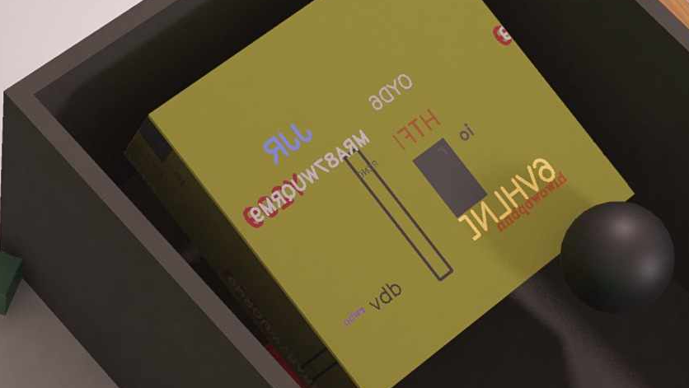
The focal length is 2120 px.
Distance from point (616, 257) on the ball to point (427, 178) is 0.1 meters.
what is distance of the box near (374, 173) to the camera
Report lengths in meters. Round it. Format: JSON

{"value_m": 1.02}

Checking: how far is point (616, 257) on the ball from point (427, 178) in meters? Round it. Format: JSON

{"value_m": 0.1}

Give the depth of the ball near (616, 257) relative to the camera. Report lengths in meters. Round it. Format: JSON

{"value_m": 1}

